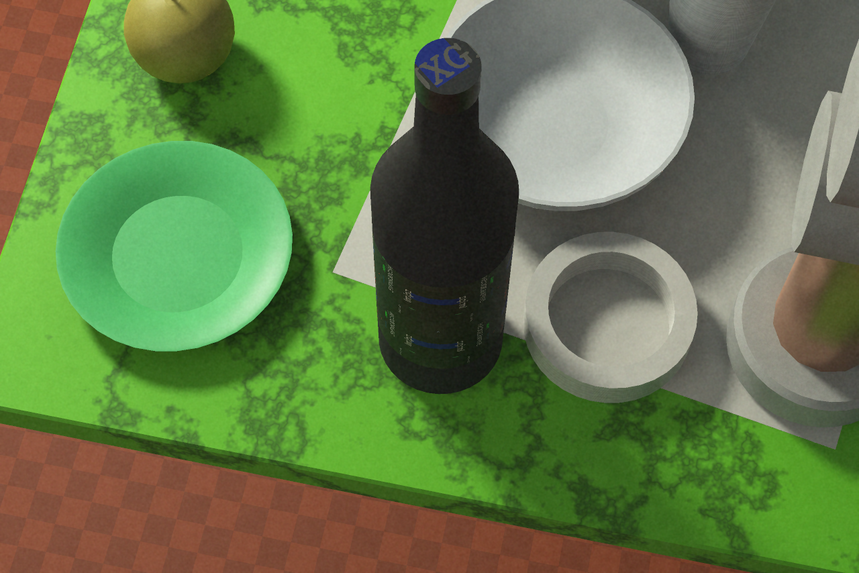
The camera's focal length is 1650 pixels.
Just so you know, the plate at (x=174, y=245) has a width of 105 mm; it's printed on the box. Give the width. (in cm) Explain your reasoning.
True size = 10.5 cm (as stated)
Answer: 10.5 cm
